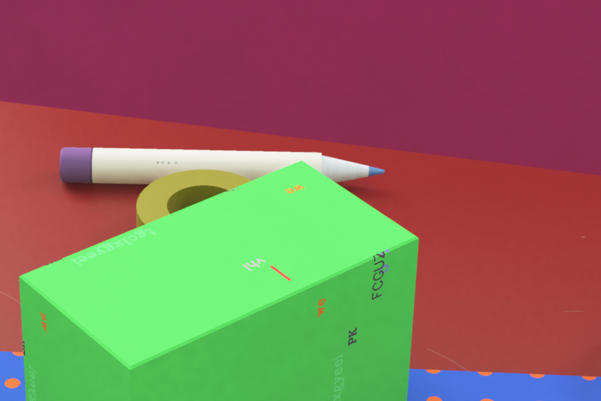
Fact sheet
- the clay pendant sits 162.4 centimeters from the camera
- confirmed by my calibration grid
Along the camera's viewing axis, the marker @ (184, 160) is 90.6 centimeters out.
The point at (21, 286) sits 70.8 centimeters from the camera.
